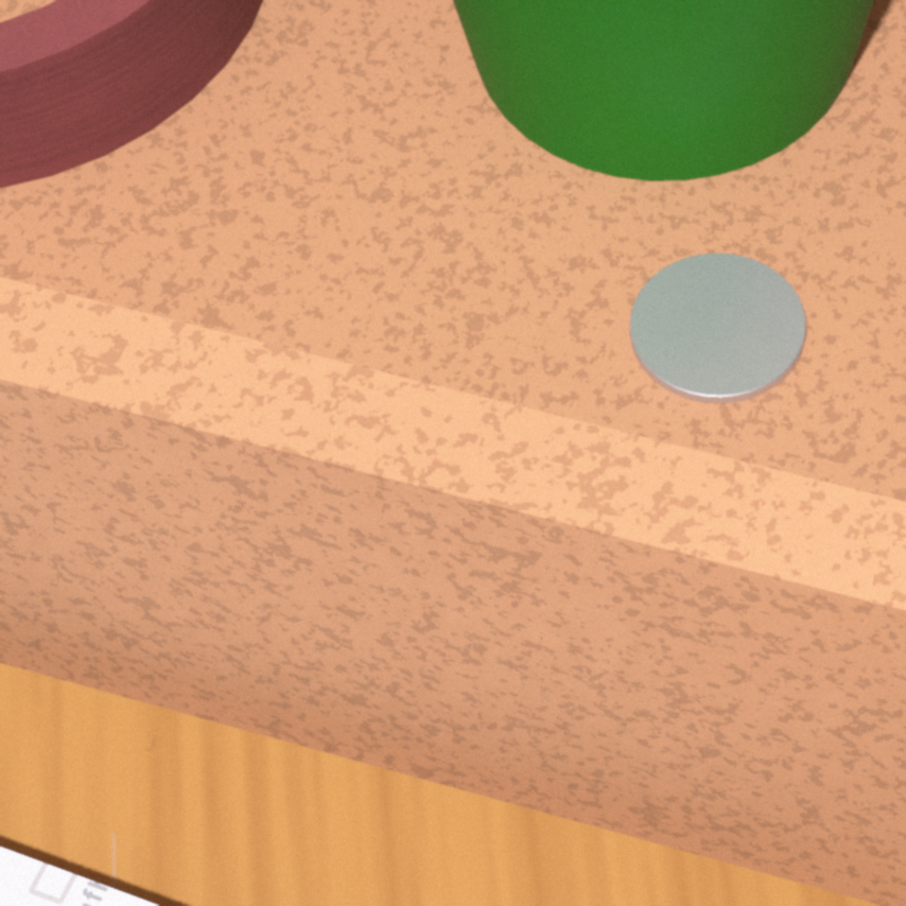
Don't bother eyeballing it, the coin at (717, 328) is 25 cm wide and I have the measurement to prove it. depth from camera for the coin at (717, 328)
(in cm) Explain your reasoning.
25 cm can't be right, so I'll go by the picture.
Real size ≈ 2.5 cm
Edge pixels: (629, 327), (805, 327)
Apparent size = 805 - 629 = 176 px
Focal length ≈ 2450 px
Depth = focal length · real size / apparent size = 2450 · 2.5 / 176 = 34.8 cm
